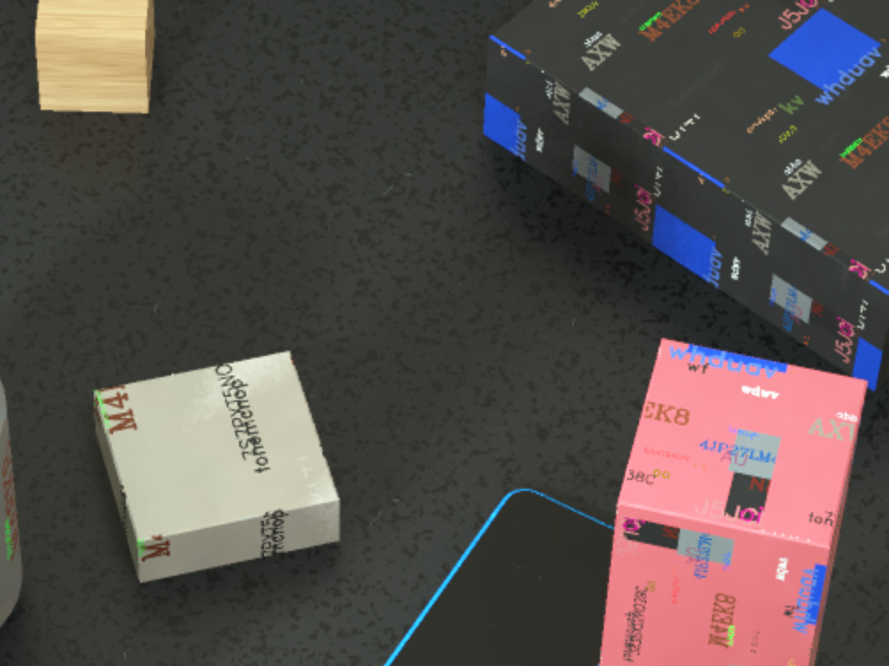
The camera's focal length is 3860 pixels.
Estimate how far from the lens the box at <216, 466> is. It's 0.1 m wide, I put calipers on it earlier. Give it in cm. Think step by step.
Physical size ≈ 10.0 cm (as stated)
Edge pixels: (111, 488), (319, 443)
Size in the image = √((319 - 111)² + (488 - 443)²) = 213 px
Distance = focal length × physical size / size in the image = 3860 × 10.0 / 213 = 181.2 cm
